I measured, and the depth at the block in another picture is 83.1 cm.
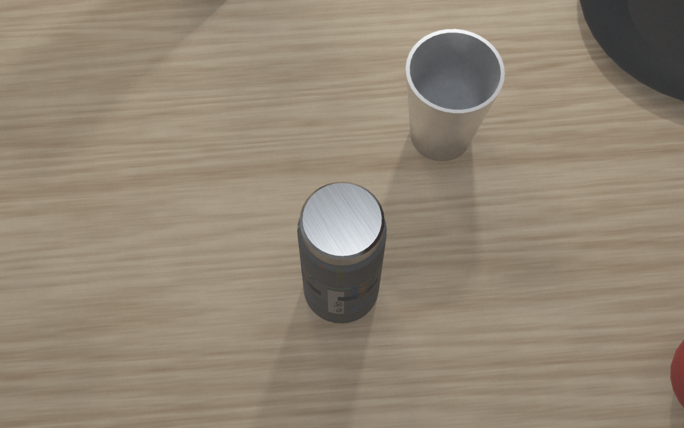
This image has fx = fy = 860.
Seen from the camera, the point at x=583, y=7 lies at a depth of 80 cm.
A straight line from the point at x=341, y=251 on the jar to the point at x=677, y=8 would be 46.4 cm long.
